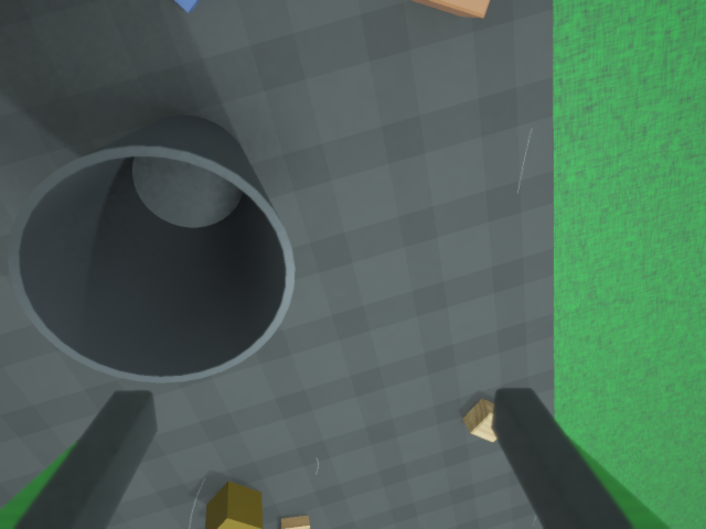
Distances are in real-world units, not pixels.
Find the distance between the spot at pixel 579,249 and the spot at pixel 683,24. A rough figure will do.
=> About 61 centimetres
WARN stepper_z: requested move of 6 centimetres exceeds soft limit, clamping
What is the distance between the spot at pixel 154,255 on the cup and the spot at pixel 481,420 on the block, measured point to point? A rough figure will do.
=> About 27 centimetres
